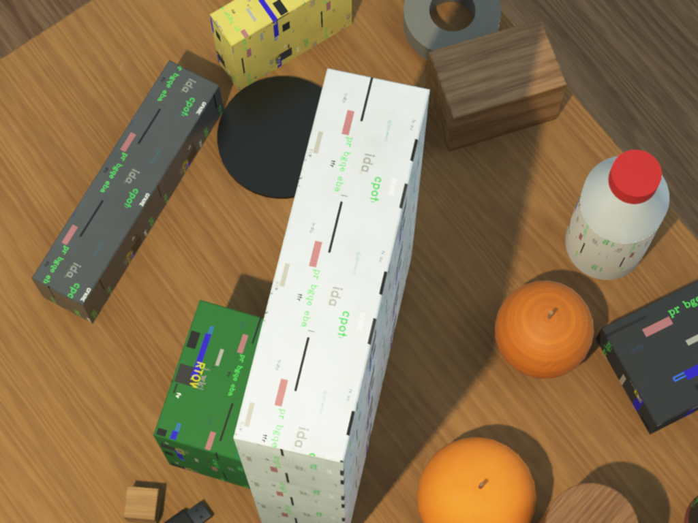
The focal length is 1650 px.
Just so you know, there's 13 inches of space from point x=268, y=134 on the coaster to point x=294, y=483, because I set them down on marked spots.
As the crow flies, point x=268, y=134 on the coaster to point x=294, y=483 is 13 inches.
